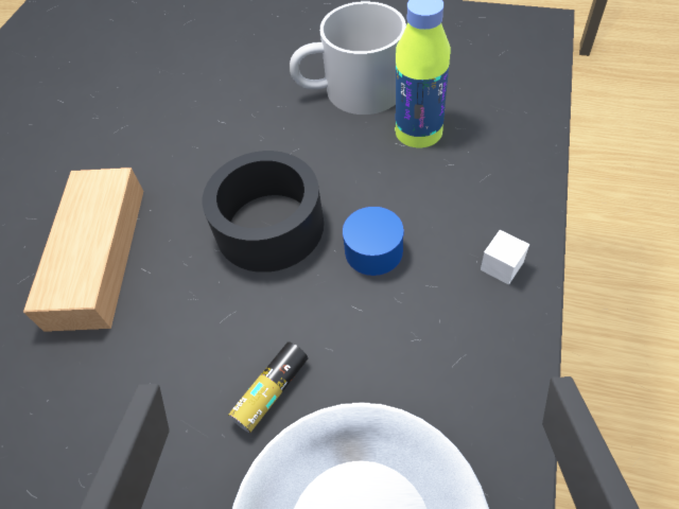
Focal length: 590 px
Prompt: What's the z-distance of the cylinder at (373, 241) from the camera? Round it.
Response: Around 19 inches.

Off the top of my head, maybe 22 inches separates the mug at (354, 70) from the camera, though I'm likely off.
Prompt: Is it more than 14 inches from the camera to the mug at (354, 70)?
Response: Yep.

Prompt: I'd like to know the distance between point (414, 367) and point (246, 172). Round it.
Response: Around 9 inches.

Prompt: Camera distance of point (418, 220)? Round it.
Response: Around 21 inches.

